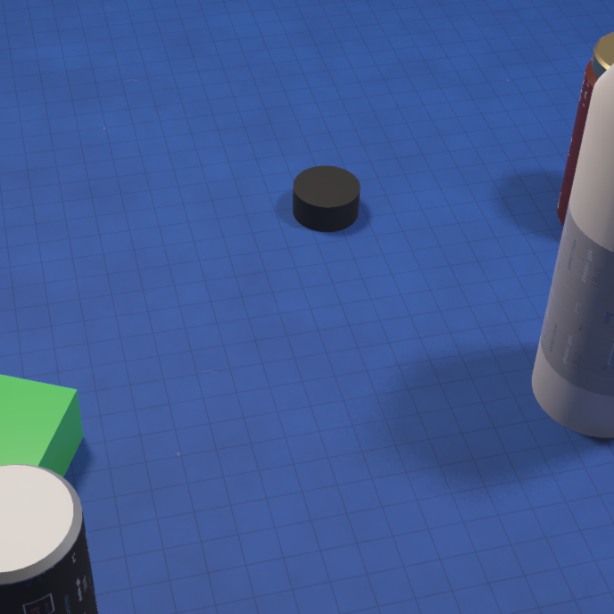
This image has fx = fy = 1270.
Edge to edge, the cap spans 2in.
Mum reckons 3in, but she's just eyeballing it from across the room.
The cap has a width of 2in.
